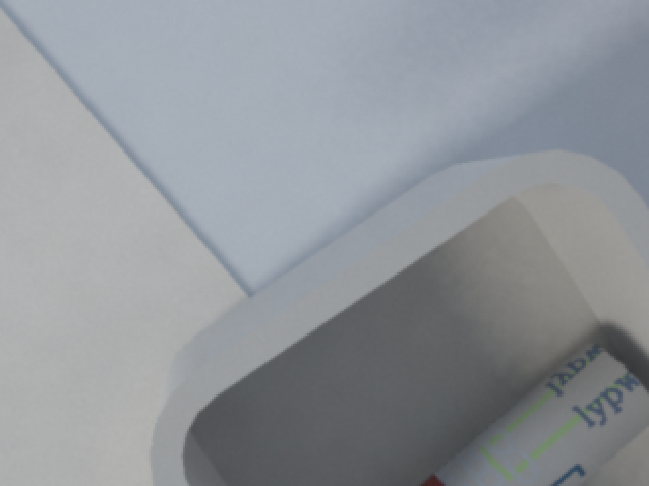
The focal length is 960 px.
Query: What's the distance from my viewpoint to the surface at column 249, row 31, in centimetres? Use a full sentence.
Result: The camera is separated from the surface at column 249, row 31 by 18.5cm.
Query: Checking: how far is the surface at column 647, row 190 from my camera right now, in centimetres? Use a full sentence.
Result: Measured from the camera, the surface at column 647, row 190 is 19.7cm away.
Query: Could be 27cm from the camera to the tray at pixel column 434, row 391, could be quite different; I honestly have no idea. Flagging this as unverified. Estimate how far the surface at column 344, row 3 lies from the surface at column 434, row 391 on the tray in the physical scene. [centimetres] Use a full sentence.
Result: The vector from the surface at column 434, row 391 on the tray to the surface at column 344, row 3 has a length of 7.7cm.
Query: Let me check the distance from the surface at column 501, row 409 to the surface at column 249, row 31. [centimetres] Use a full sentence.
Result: From the surface at column 501, row 409 to the surface at column 249, row 31 it is 8.8cm.
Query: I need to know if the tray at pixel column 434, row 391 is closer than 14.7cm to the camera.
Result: no
